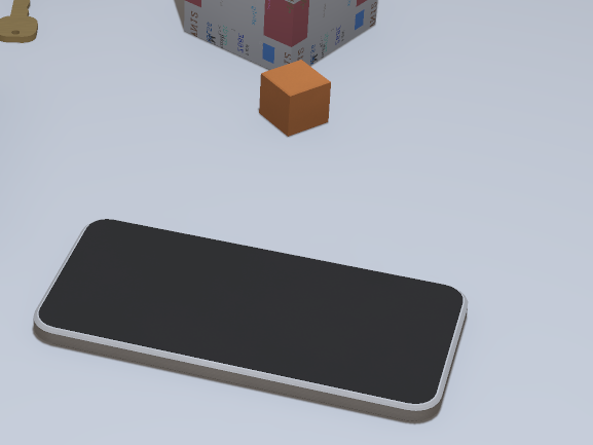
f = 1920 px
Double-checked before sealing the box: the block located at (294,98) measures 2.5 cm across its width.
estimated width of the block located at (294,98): 2.5 cm.
